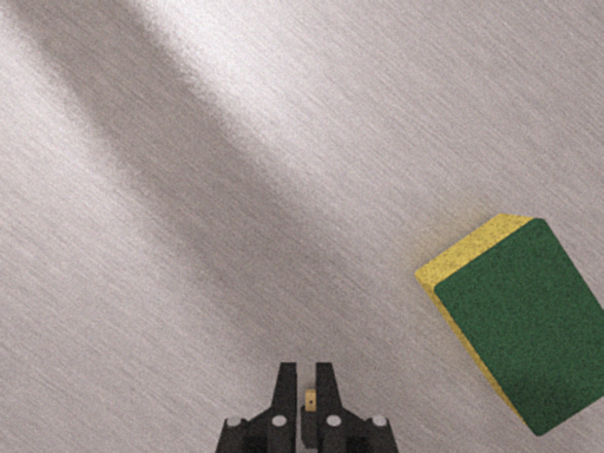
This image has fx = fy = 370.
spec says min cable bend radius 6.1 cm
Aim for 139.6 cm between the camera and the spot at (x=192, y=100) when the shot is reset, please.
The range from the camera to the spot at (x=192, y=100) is 21.4 cm.
